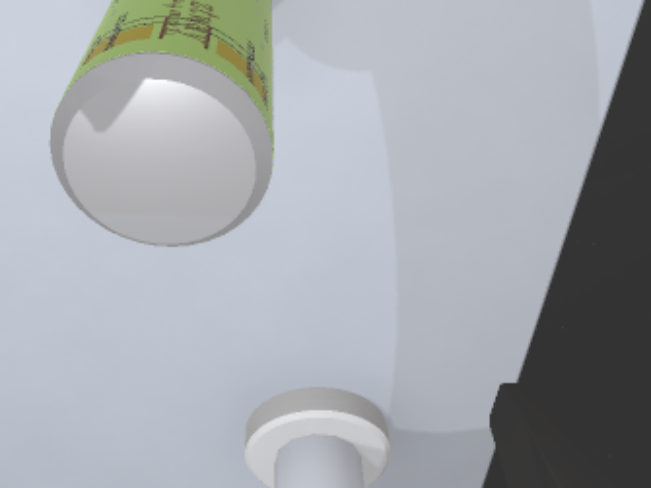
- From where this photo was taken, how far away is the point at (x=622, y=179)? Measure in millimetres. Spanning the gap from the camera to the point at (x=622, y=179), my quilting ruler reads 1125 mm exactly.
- 1125 mm
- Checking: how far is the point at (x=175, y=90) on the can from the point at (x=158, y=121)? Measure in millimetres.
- 9 mm
